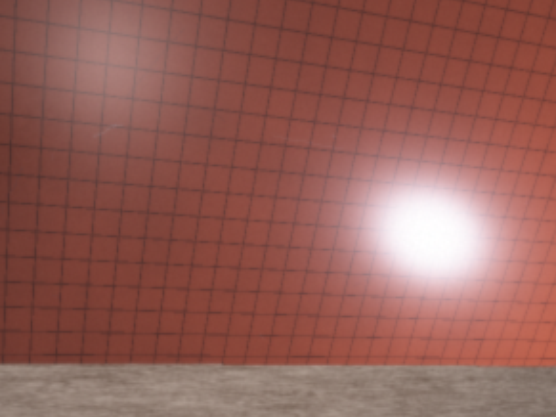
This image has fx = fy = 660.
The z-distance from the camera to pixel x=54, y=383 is 119 centimetres.
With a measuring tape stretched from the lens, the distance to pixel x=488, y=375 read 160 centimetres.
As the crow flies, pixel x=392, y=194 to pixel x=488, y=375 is 123.6 centimetres.
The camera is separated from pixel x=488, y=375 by 160 centimetres.
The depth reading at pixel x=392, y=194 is 51.1 centimetres.
